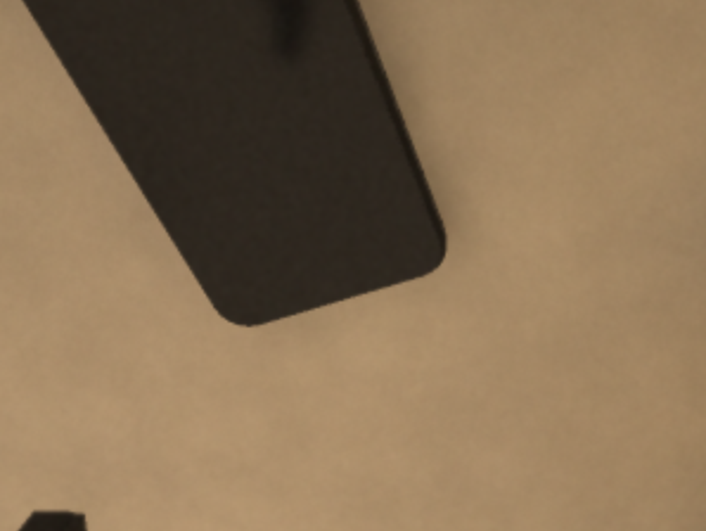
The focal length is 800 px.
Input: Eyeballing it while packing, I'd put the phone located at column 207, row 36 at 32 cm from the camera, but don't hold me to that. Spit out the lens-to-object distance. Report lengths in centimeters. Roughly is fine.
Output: 20 cm
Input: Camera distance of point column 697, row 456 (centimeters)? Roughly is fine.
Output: 27 cm
